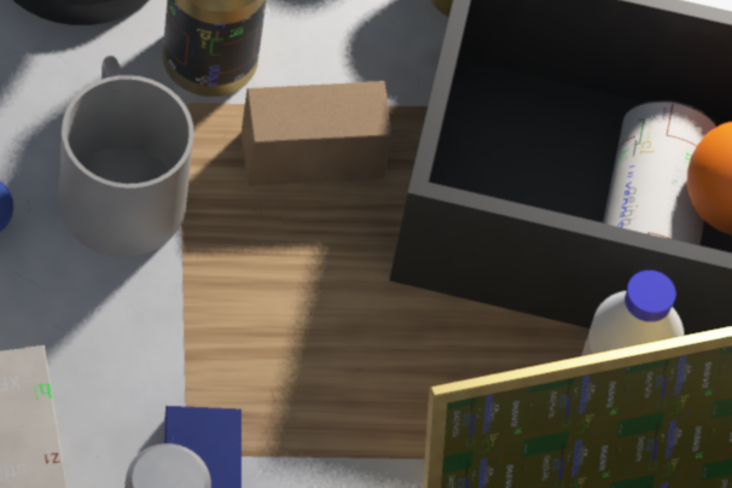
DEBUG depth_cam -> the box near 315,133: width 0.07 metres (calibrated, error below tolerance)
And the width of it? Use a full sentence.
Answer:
Measured across, the box near 315,133 comes to 0.07 metres.
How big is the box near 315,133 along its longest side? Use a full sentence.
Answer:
The true length of the box near 315,133, not its pixel size, is 0.1 metres.
